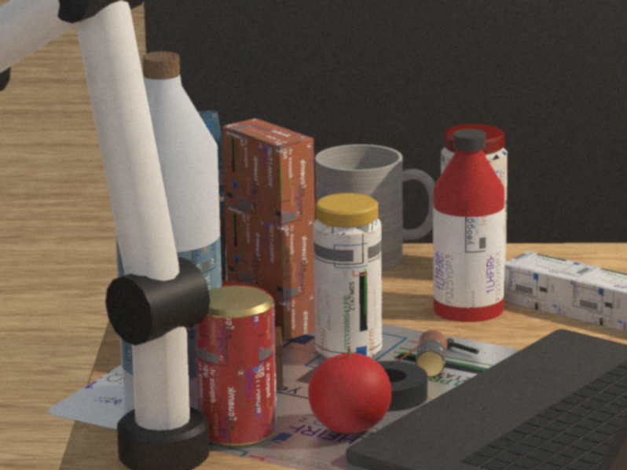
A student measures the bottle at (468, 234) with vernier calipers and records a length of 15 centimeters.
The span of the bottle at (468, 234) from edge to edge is 5 centimeters.
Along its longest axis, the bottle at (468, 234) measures 15 centimeters.
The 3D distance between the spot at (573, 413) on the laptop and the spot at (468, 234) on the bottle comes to 22 centimeters.
